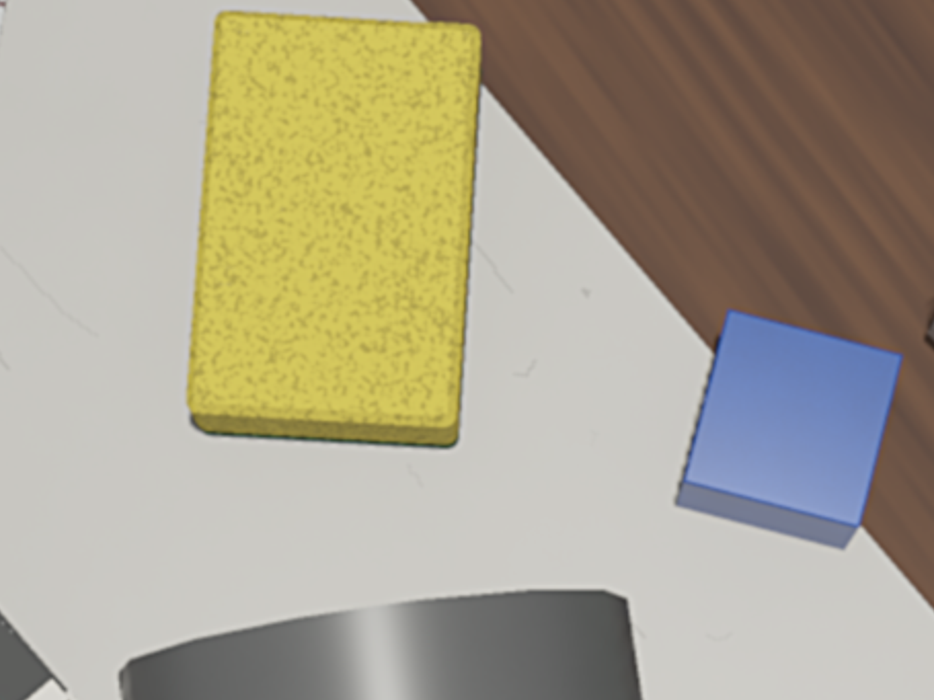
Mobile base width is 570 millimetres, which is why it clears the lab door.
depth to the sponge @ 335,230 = 783 millimetres
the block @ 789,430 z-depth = 776 millimetres
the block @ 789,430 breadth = 38 millimetres
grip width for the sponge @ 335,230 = 58 millimetres
